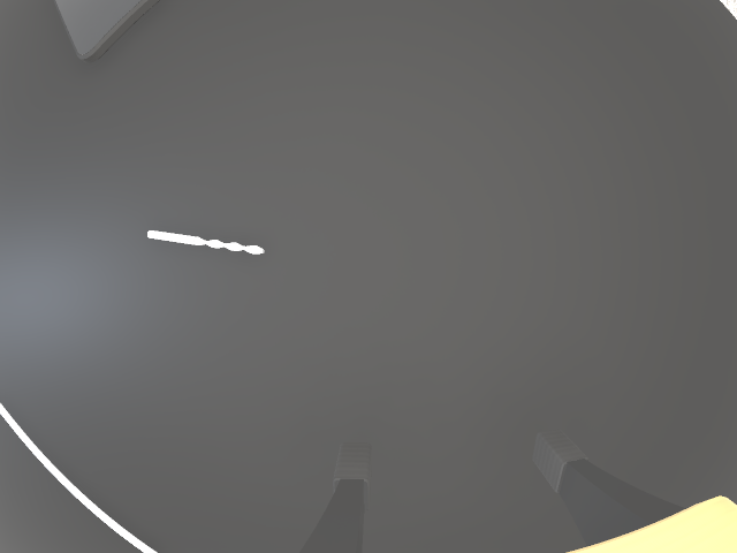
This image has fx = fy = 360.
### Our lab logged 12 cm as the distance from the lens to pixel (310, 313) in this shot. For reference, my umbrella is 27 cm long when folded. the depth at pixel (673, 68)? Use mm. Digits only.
108

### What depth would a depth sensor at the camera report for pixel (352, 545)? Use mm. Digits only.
54

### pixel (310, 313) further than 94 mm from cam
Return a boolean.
true

